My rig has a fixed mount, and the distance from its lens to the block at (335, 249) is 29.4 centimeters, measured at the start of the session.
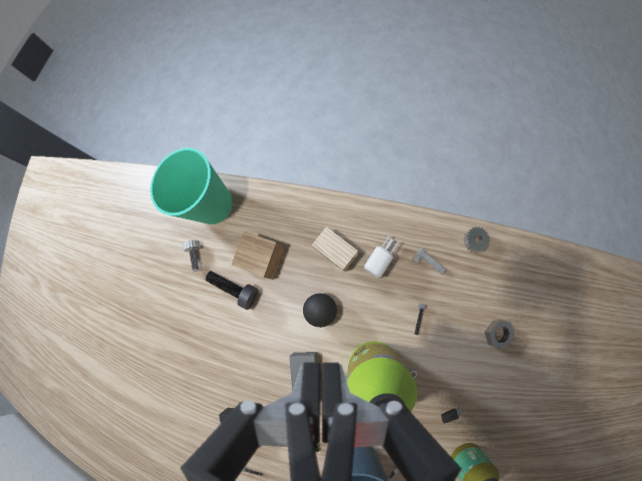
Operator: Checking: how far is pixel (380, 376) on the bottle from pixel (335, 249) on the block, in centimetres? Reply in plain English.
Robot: Taking depth into account, pixel (380, 376) on the bottle and pixel (335, 249) on the block are 13.6 centimeters apart.
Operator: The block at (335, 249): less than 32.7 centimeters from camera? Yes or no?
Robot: Yes.
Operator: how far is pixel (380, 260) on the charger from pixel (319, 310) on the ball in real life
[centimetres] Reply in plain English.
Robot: The vector from pixel (319, 310) on the ball to pixel (380, 260) on the charger has a length of 7.4 centimeters.
